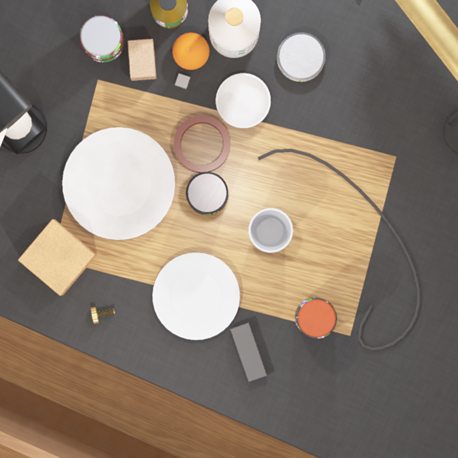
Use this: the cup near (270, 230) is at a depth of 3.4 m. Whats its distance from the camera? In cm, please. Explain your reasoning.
Depth = 340.0 cm (given)
Answer: 340.0 cm
